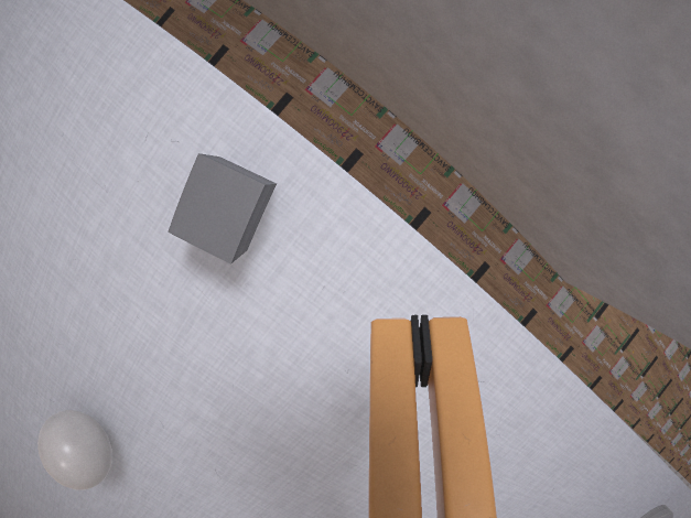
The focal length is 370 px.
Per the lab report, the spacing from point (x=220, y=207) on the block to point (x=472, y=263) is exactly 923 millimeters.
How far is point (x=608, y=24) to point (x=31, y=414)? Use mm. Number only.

487

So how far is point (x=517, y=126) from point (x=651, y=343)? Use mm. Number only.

1251

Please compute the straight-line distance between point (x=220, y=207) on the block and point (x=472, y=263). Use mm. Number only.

923

